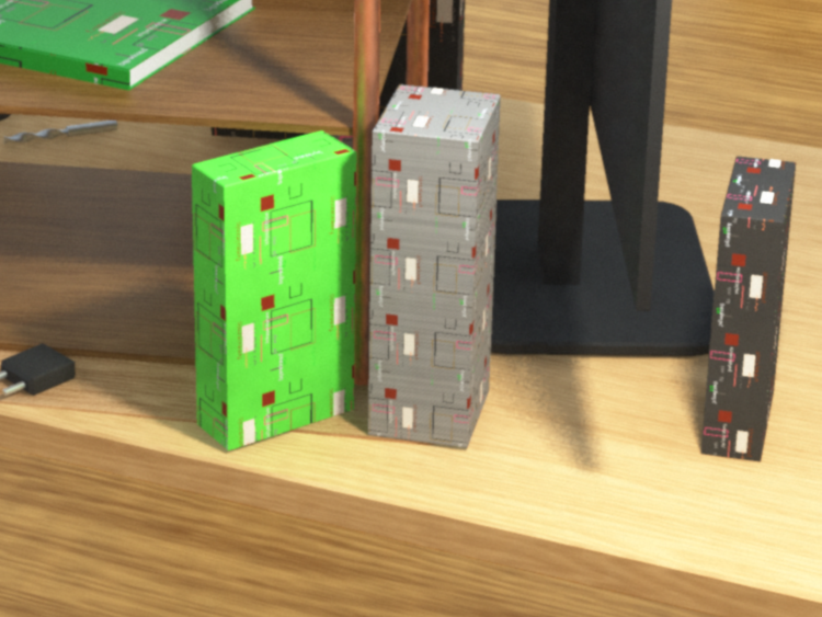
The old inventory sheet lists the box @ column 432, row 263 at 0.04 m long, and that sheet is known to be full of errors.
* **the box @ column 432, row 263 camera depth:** 1.42 m
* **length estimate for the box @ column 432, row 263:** 0.22 m
